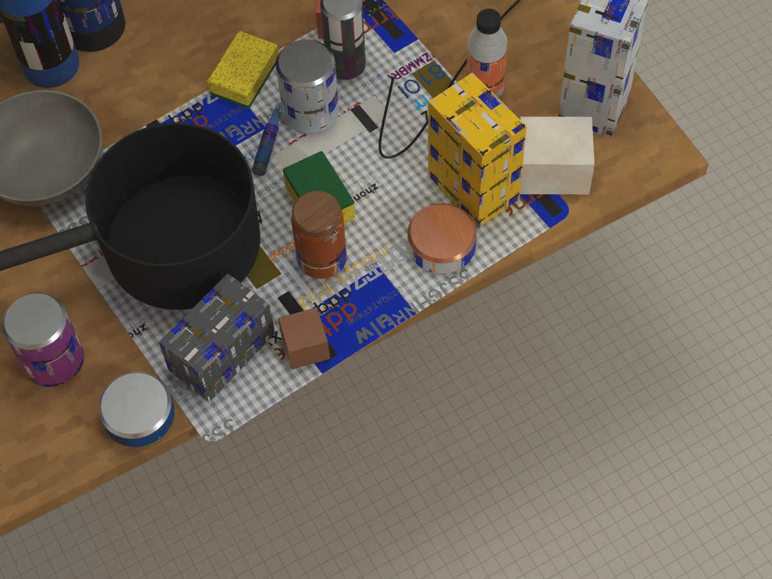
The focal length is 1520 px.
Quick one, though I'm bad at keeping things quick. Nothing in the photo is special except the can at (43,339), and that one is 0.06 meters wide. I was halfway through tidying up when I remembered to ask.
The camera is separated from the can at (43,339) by 1.42 meters.
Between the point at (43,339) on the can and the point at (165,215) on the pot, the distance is 0.22 meters.
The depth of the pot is 1.58 meters.
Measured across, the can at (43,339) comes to 0.06 meters.
